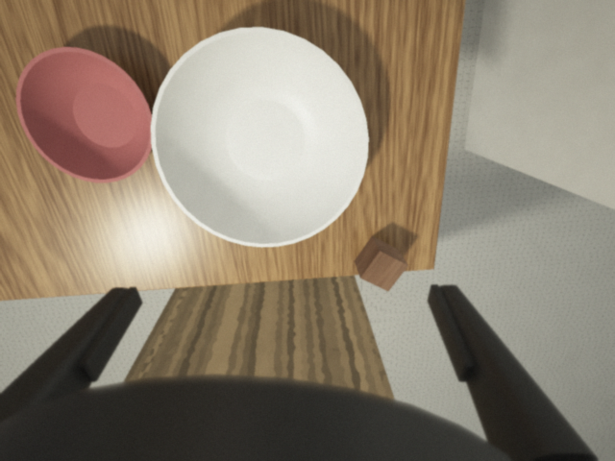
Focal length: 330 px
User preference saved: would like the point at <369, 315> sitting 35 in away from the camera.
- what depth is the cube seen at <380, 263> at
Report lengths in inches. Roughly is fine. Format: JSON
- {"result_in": 13}
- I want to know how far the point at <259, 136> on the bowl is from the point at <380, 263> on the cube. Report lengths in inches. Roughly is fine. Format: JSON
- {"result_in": 6}
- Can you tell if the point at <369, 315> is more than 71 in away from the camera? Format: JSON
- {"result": false}
